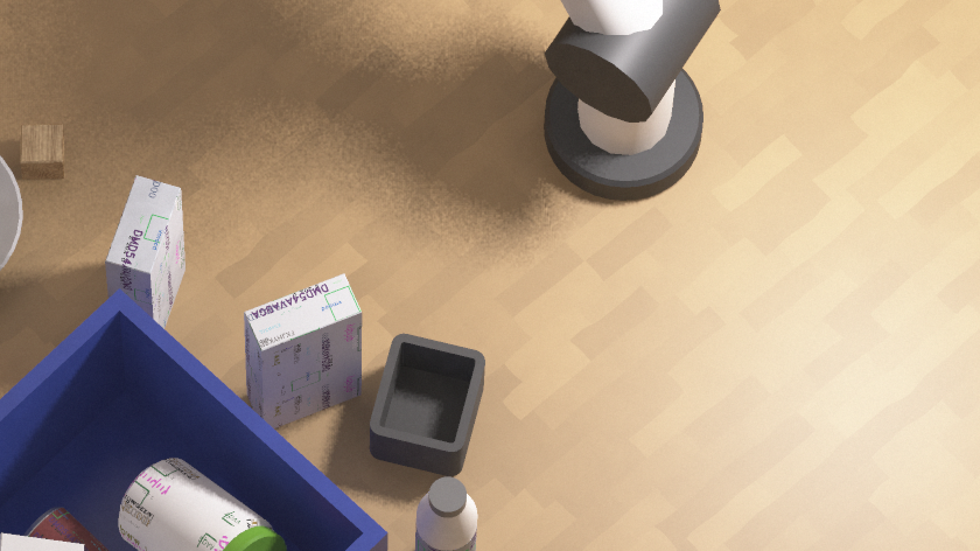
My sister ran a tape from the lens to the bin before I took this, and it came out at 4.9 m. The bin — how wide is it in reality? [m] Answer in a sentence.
The physical width of the bin comes out to 0.09 m.
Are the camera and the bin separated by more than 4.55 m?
Yes
